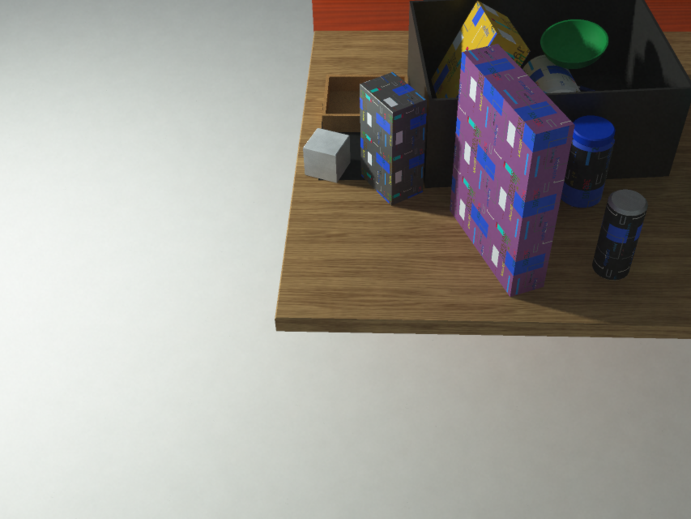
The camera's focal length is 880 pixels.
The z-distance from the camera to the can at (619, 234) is 120.9 cm.
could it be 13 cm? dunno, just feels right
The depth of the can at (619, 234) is 120.9 cm.
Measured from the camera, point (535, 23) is 156.2 cm away.
